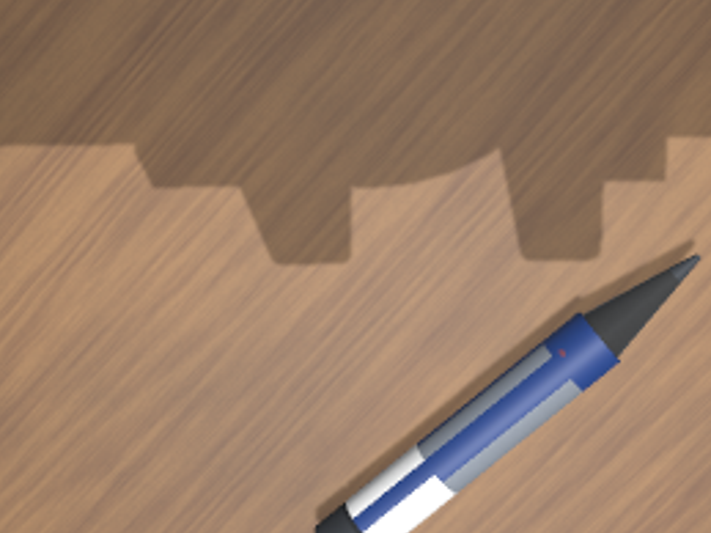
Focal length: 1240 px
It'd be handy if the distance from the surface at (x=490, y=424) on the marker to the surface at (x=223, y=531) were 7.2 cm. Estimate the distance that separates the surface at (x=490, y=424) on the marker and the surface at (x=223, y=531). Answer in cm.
The distance is about 5.7 cm.

